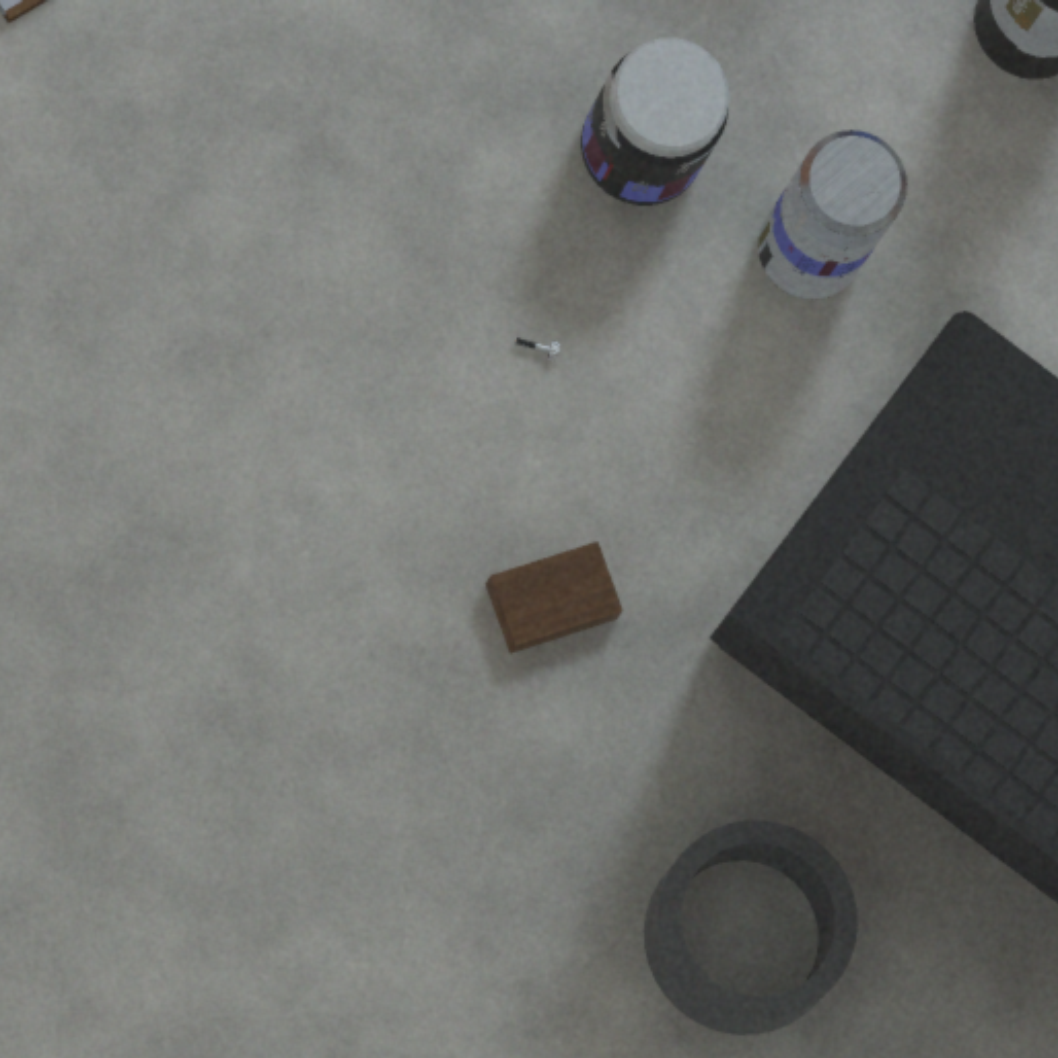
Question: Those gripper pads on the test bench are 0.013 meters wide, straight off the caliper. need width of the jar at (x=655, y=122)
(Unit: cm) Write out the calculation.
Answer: Depth ≈ 416.8 cm
Opposite edges: (602, 89), (708, 153)
Span in the image = sqrt((708 - 602)^2 + (153 - 89)^2) = 124 px
Focal length ≈ 8540 px
Actual span = depth * span in the image / focal length = 416.8 * 124 / 8540 = 6.1 cm
